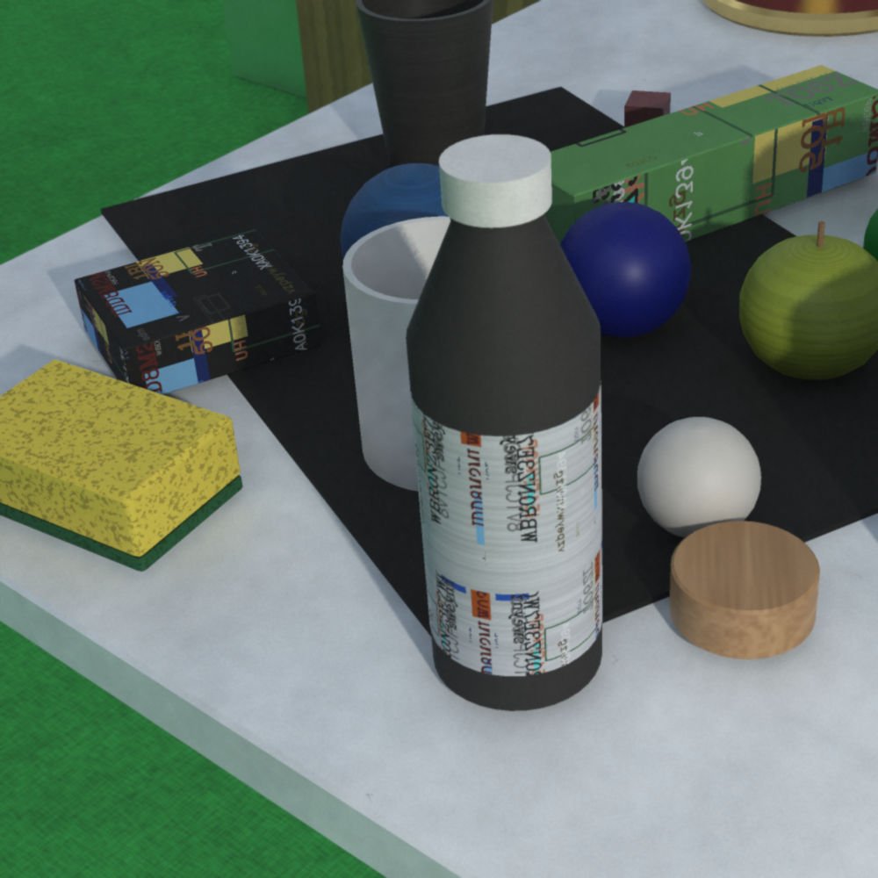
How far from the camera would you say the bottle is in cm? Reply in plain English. 45.4 centimetres or so.
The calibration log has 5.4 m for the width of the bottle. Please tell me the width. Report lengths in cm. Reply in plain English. About 5.4 centimetres, going by the photo. Is 5.4 m a typo?
